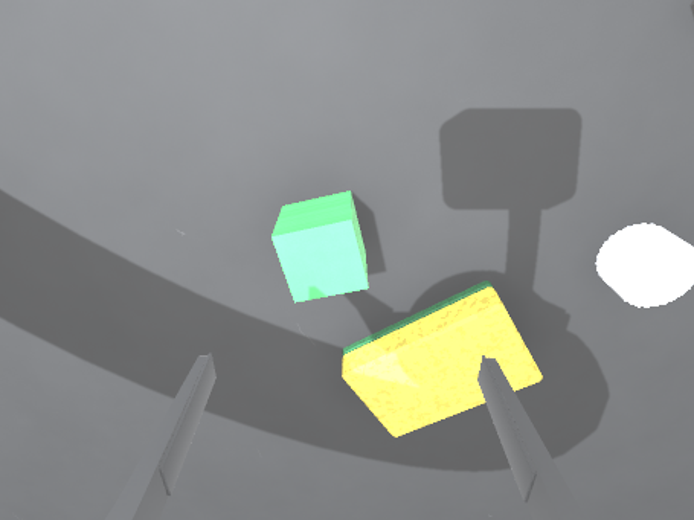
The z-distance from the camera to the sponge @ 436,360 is 24.8 cm.
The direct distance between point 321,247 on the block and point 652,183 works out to 17.9 cm.
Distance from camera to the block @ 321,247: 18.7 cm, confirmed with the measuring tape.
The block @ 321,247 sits 18.7 cm from the camera.
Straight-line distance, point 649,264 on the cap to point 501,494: 23 cm.
